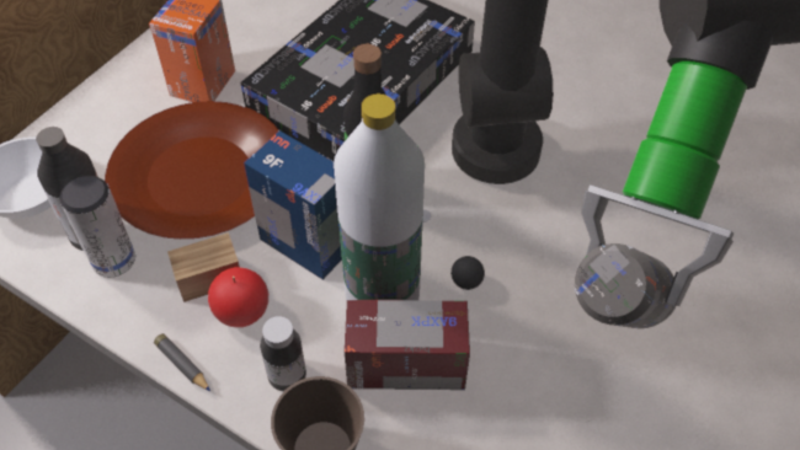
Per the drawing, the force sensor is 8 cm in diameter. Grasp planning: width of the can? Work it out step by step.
Distance ~ 97.0 cm
Edge pixels: (76, 237), (120, 216)
Span in the image = sqrt((120 - 76)**2 + (237 - 216)**2) = 49 px
Focal length ~ 870 px
Actual span = distance * span in the image / focal length = 97.0 * 49 / 870 = 5.5 cm
